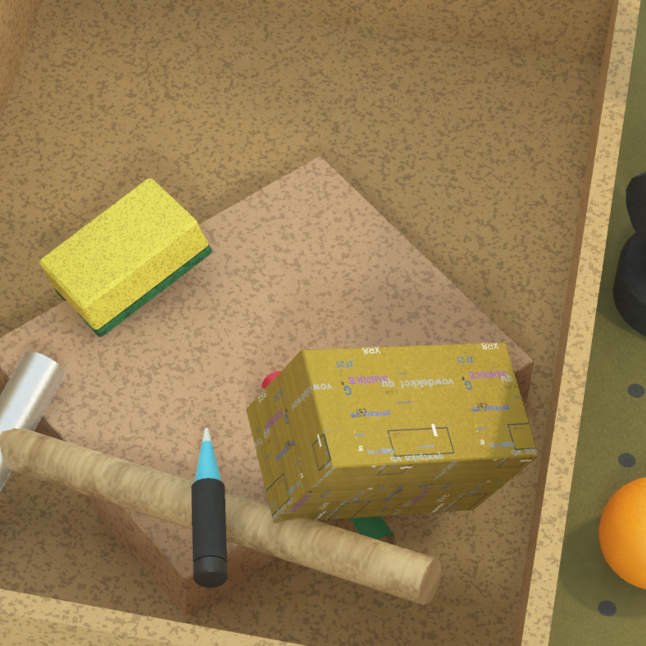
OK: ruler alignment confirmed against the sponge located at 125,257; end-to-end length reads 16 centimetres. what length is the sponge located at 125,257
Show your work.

Actual span ≈ 16.0 cm (your figure)
There's nothing to calculate: the length is 16.0 cm.
